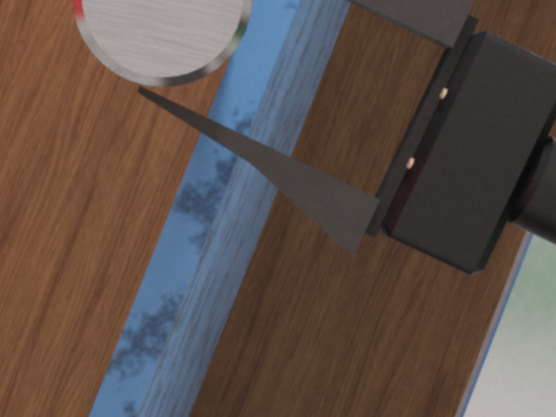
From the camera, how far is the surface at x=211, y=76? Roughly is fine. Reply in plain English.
Measured from the camera, the surface at x=211, y=76 is 182 cm away.
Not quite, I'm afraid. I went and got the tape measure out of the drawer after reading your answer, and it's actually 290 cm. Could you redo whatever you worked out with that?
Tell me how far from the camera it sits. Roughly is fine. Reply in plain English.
The distance between the lens and the surface at x=211, y=76 is 290 cm.
